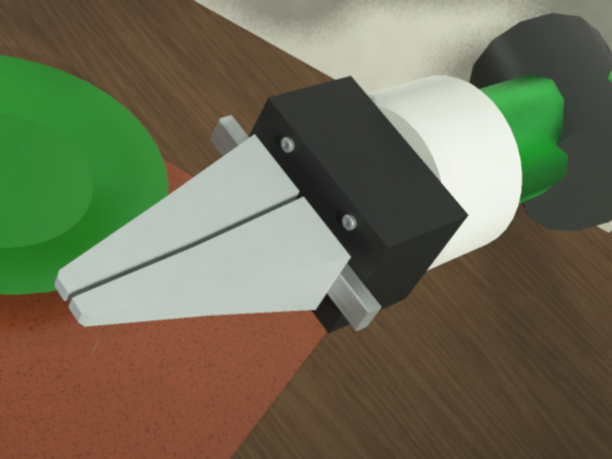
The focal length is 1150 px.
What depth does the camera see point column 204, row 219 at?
~13.9 in.
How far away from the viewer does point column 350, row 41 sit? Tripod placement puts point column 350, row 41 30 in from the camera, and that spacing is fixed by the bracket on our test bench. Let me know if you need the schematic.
30 in.
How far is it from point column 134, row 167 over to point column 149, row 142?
~0.9 in.
